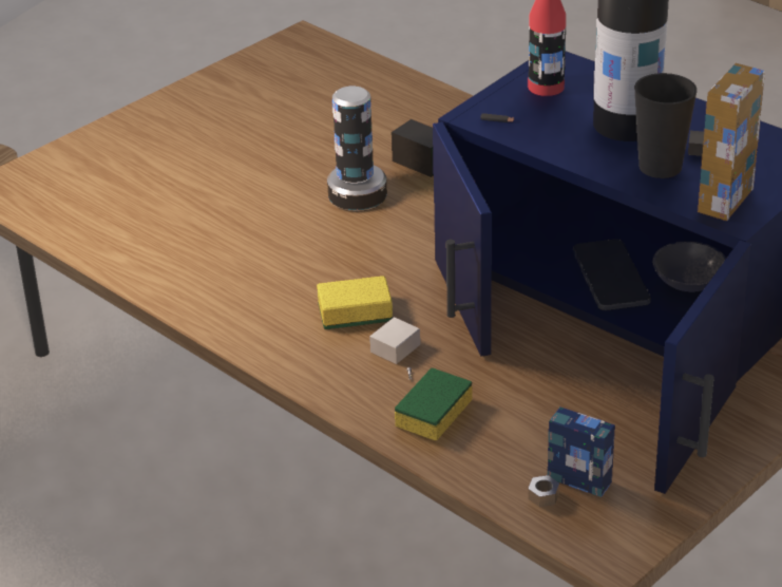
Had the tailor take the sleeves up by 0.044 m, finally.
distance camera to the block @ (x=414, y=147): 2.64 m
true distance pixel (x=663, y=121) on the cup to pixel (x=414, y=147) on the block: 0.56 m
